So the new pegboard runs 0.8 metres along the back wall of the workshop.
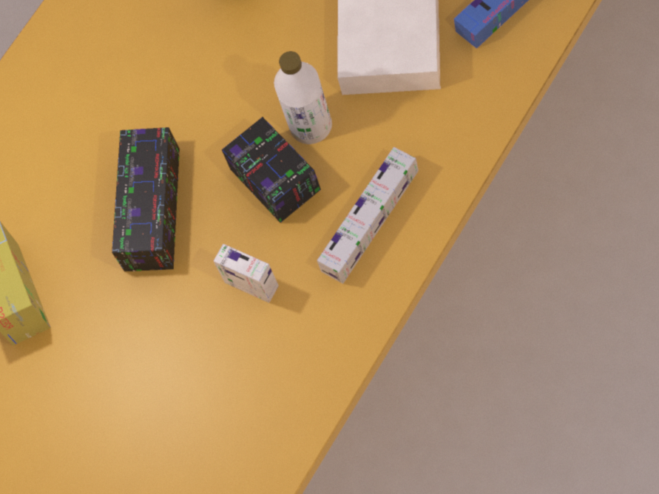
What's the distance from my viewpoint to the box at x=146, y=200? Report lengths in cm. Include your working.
Physical span ≈ 8.9 cm
Opposite edges: (115, 197), (176, 200)
Apparent span = √((176 - 115)² + (200 - 197)²) = 61 px
Focal length ≈ 1660 px
Depth = focal length × physical span / apparent span = 1660 × 8.9 / 61 = 242.2 cm
